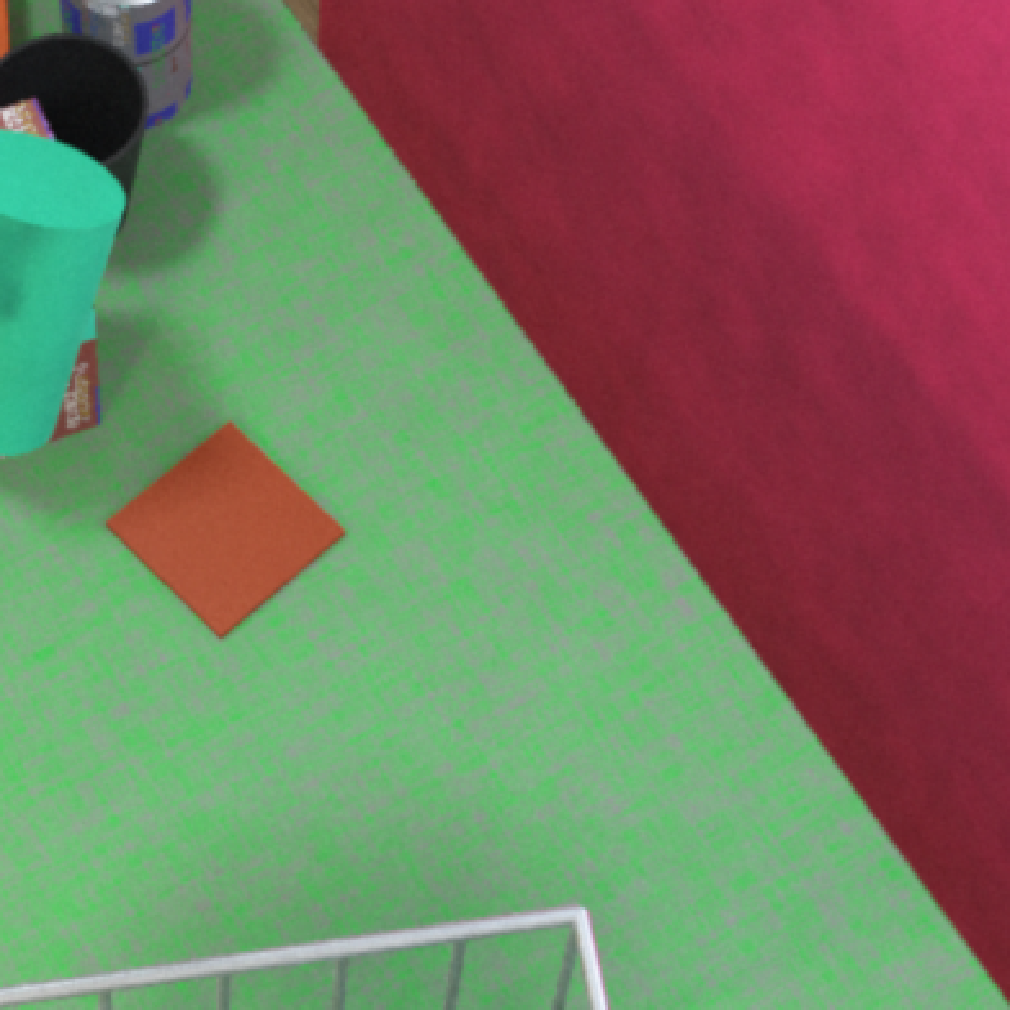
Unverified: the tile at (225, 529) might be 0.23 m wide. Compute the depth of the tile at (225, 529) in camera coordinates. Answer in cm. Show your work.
True size ≈ 8.1 cm
Endpoints: (168, 584), (281, 472)
Size in pixels = √((281 - 168)² + (584 - 472)²) = 159 px
Focal length ≈ 3780 px
Distance = focal length × true size / size in pixels = 3780 × 8.1 / 159 = 192.6 cm
